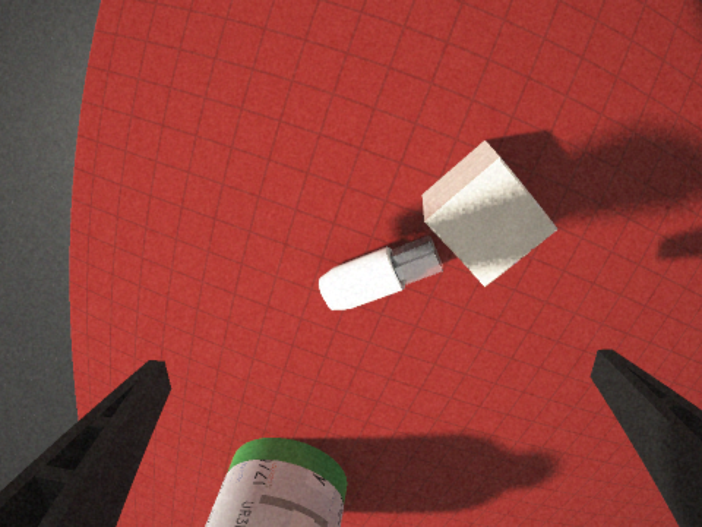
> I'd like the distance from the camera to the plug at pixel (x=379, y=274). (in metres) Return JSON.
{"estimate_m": 0.156}
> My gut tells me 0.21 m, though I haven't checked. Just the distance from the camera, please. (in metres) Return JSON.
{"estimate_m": 0.156}
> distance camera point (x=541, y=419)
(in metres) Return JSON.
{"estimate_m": 0.192}
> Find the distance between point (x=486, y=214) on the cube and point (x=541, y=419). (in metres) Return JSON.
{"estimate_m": 0.119}
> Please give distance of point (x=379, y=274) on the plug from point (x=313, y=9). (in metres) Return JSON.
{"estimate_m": 0.091}
